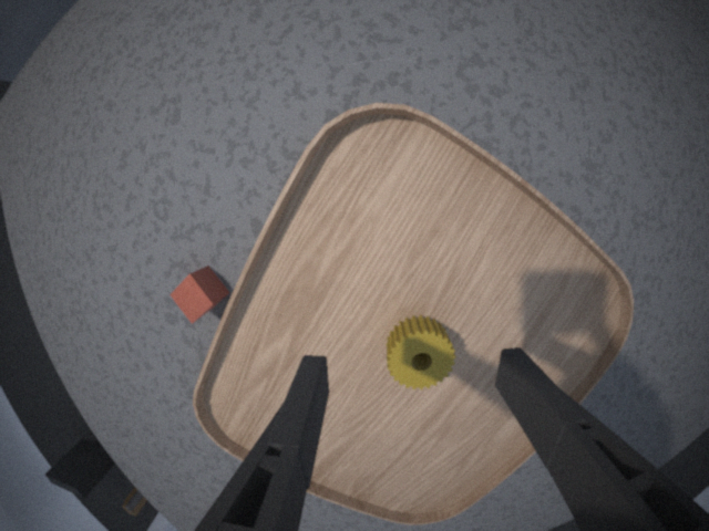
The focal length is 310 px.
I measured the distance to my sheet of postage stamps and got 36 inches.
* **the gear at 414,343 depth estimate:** 6.3 inches
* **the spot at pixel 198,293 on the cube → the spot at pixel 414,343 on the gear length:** 5 inches
